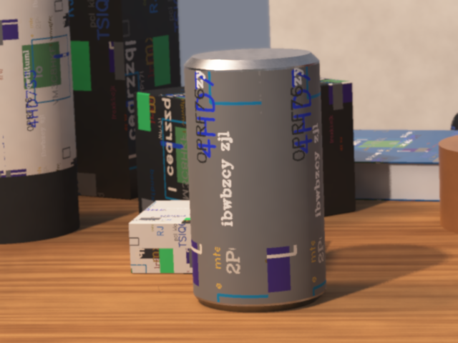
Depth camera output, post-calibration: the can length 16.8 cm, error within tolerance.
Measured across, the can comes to 8.4 cm.
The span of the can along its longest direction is 16.8 cm.
